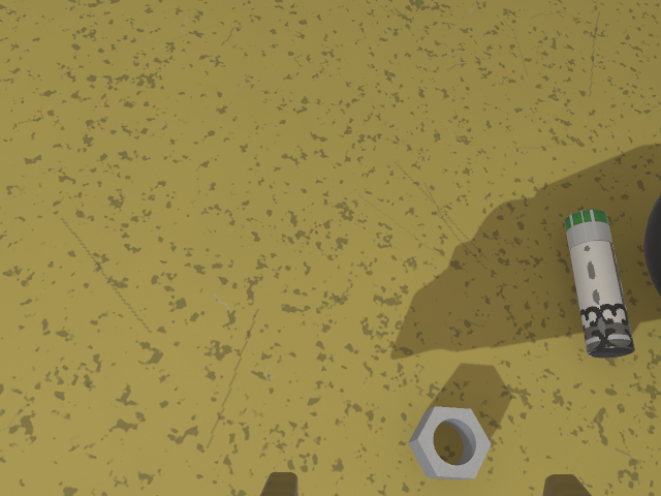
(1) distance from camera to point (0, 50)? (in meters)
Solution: 0.21 metres
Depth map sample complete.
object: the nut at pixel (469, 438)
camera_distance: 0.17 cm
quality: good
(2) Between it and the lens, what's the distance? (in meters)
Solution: I think there's been a mix-up: it looks like 0.171 metres, not 0.17 cm.
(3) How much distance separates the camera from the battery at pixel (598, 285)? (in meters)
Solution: 0.191 metres
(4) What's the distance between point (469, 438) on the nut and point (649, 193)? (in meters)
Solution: 0.128 metres
